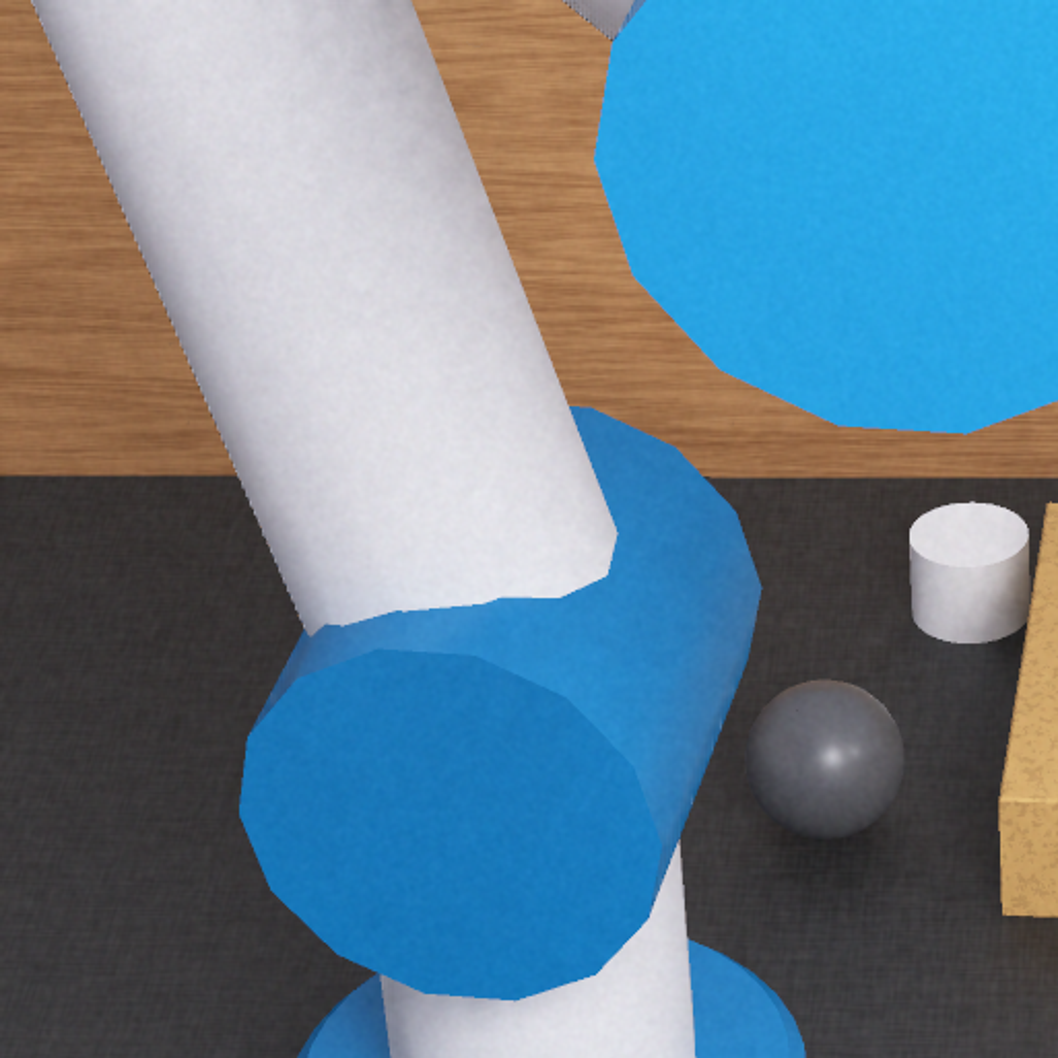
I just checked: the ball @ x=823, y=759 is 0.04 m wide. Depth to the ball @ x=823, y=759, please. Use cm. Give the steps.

True size = 4.0 cm (as stated)
Endpoints: (745, 759), (904, 759)
Size in pixels = 904 - 745 = 159 px
Focal length ~ 4690 px
Depth = focal length * true size / size in pixels = 4690 * 4.0 / 159 = 118.0 cm
